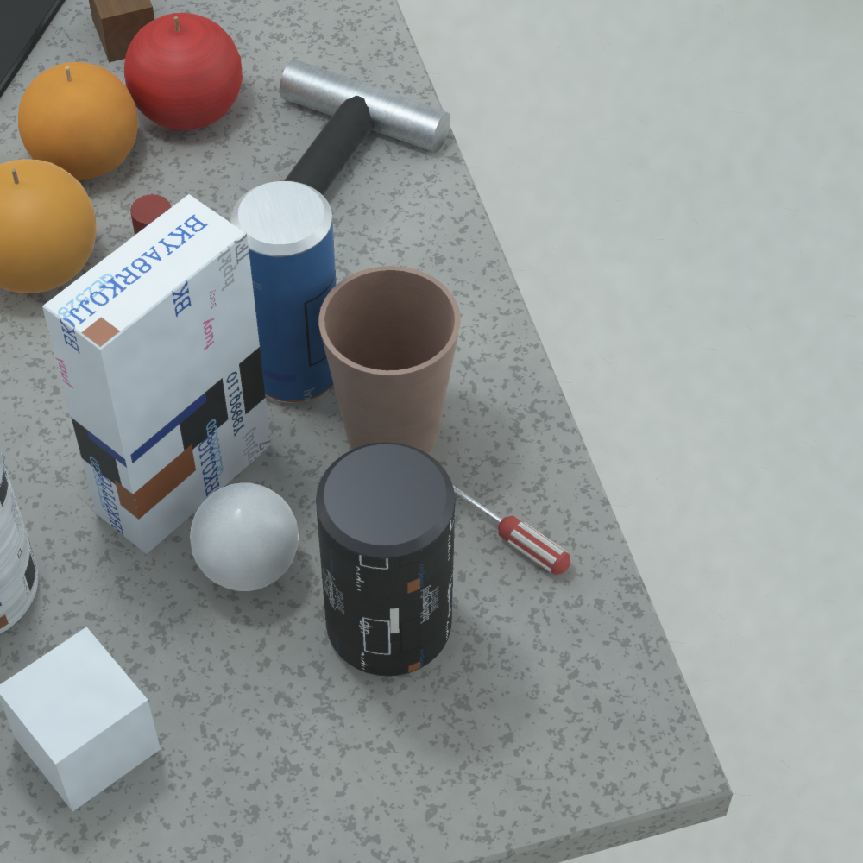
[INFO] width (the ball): 55 millimeters
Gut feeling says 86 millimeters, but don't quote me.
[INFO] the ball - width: 55 millimeters
